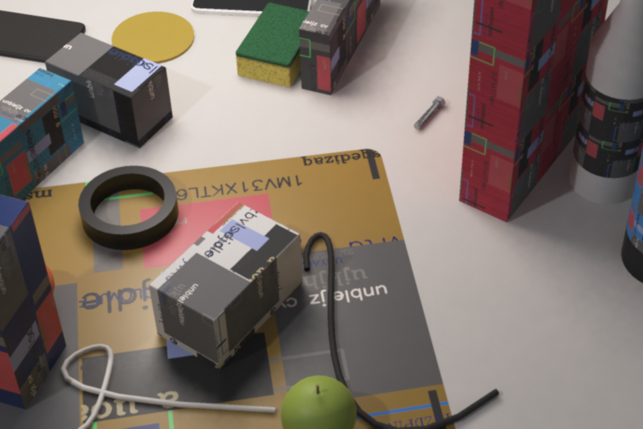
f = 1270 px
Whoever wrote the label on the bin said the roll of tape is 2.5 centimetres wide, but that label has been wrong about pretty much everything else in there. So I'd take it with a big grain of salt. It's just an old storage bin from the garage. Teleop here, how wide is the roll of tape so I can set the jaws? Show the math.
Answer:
Distance ≈ 130.8 cm
Opposite edges: (80, 215), (177, 199)
Size in the image = sqrt((177 - 80)^2 + (215 - 199)^2) = 98 px
True size = distance * size in the image / focal length = 130.8 * 98 / 1270 = 10.1 cm
